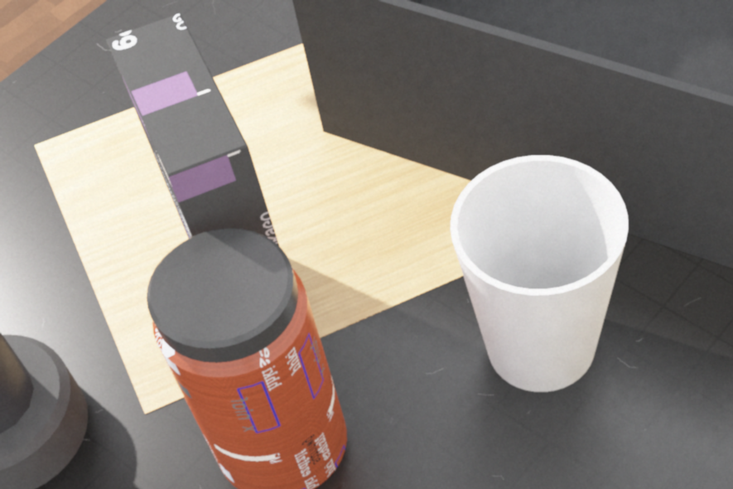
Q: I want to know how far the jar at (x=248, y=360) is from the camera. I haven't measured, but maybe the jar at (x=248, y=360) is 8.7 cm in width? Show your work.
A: Real size ≈ 6.4 cm
Opposite edges: (185, 396), (317, 330)
Size in the image = √((317 − 185)² + (396 − 330)²) = 148 px
Focal length ≈ 1220 px
Depth = focal length × real size ÷ size in the image = 1220 × 6.4 ÷ 148 = 52.8 cm
